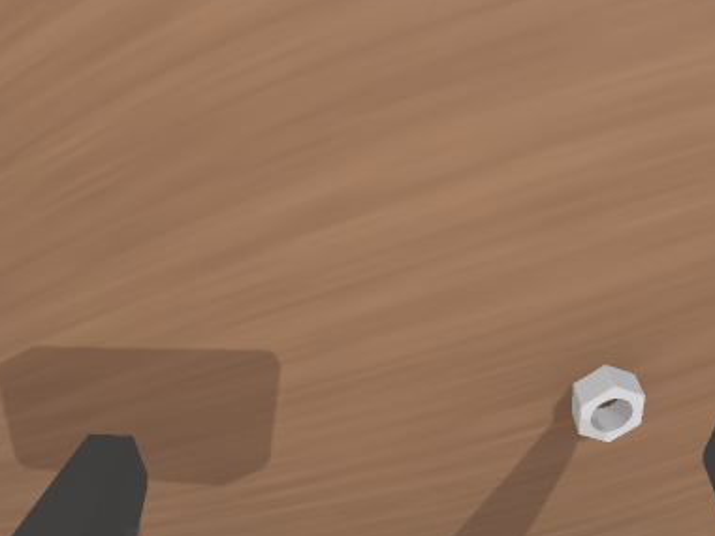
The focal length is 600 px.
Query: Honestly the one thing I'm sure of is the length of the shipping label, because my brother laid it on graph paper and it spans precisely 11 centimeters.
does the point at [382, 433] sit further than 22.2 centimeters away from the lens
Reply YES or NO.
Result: NO.
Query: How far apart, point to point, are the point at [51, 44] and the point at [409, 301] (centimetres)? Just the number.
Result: 9.2
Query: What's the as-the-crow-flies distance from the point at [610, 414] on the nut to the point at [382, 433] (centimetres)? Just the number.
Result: 5.8
